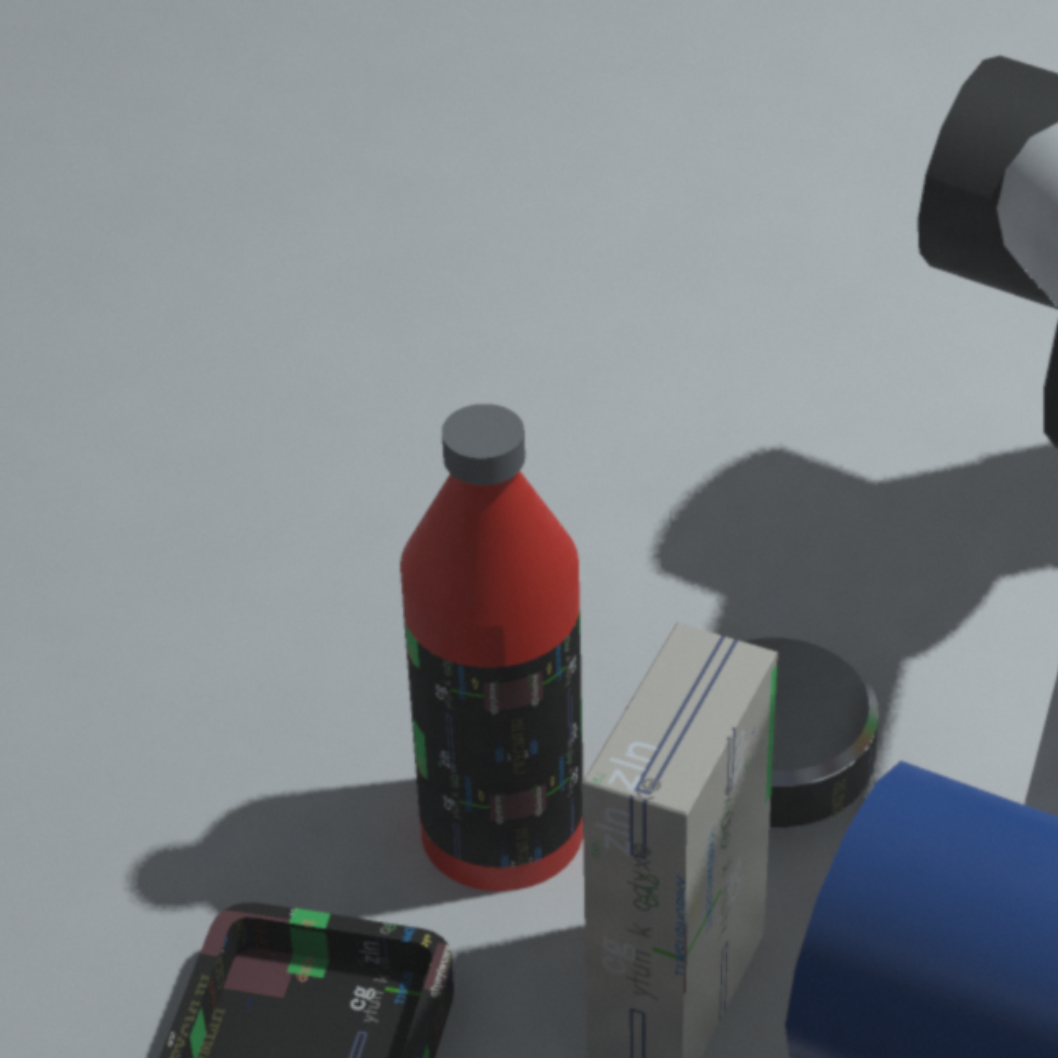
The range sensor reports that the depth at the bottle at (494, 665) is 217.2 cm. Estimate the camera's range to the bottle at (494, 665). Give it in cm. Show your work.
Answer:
Distance = 217.2 cm, as given
Answer: 217.2 cm
